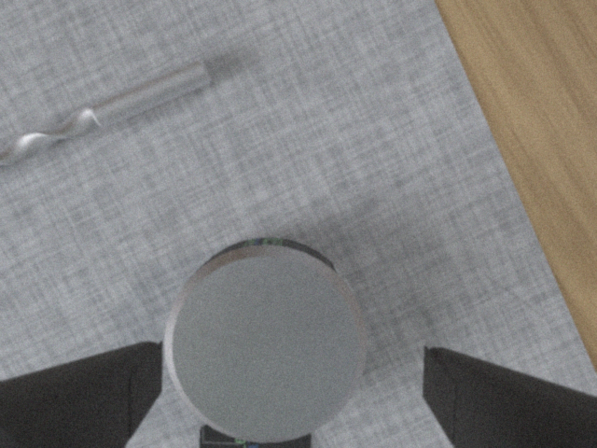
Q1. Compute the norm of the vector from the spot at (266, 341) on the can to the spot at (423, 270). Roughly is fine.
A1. 8 centimetres

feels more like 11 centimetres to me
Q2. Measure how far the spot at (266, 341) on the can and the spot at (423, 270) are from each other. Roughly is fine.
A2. 8 centimetres

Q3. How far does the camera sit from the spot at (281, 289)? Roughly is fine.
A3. 22 centimetres

